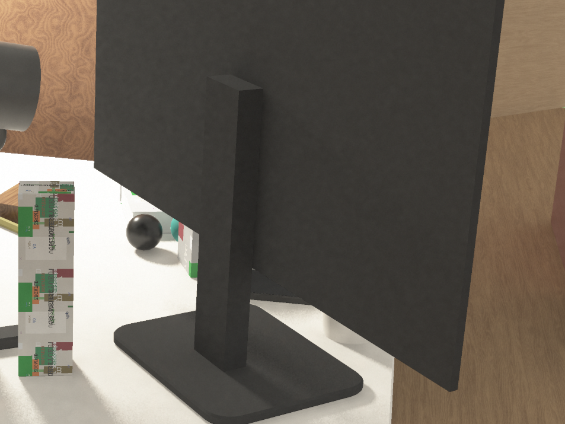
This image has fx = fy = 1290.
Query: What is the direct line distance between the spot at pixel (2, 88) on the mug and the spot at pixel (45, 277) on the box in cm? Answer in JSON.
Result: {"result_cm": 21.8}
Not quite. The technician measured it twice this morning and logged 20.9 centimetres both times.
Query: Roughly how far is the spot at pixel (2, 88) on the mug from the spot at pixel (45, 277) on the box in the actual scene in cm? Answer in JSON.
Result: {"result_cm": 20.9}
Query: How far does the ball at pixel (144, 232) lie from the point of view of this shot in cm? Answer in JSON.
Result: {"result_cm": 143.3}
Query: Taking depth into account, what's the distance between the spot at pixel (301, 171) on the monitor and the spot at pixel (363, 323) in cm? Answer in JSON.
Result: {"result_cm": 13.8}
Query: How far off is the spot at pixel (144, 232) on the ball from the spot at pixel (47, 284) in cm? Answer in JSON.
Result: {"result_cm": 32}
